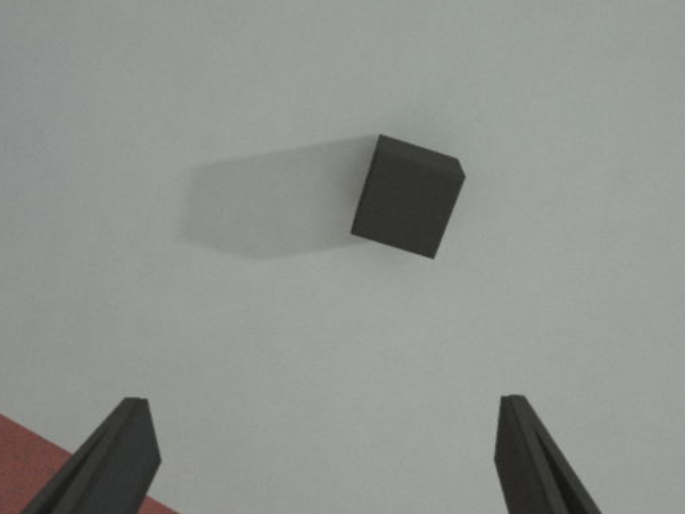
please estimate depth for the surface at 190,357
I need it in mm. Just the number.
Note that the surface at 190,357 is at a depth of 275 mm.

275

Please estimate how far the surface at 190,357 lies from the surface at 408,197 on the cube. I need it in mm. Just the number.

143

